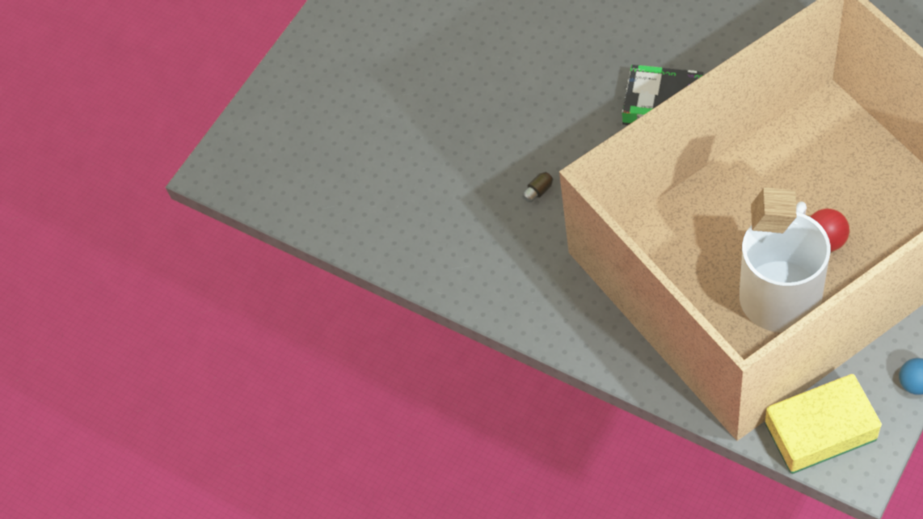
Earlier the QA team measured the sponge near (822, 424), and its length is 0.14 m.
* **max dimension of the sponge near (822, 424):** 0.14 m
